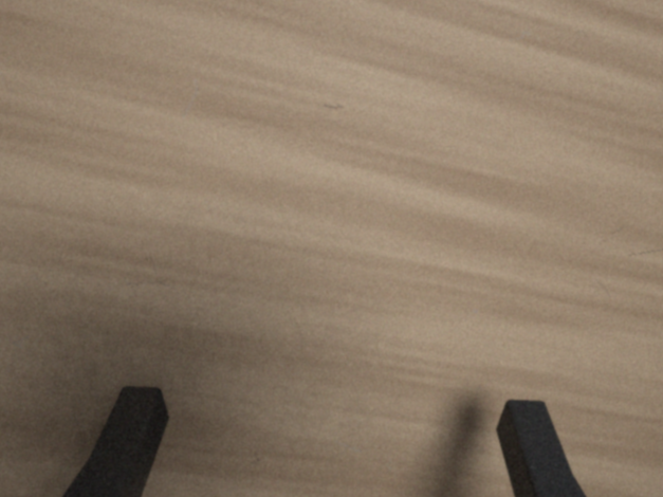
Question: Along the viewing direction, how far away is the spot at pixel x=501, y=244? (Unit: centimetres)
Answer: 12

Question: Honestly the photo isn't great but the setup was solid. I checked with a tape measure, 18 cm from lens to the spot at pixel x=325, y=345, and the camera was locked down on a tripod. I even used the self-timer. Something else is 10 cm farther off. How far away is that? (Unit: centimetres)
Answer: 28

